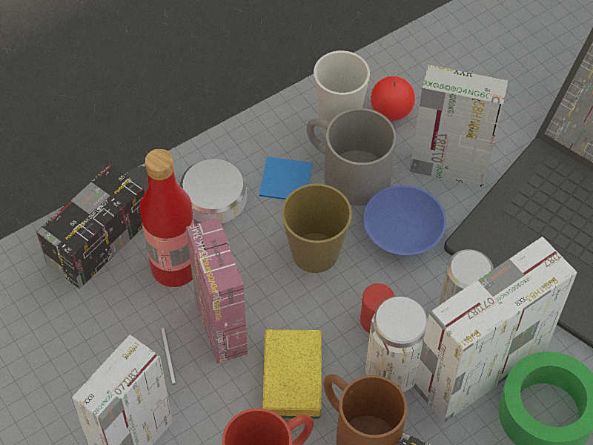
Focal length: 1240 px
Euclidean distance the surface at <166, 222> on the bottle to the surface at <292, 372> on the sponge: 0.23 meters
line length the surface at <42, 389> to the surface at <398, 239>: 0.48 meters
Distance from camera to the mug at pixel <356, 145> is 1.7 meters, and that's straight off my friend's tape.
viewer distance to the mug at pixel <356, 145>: 1.7 meters
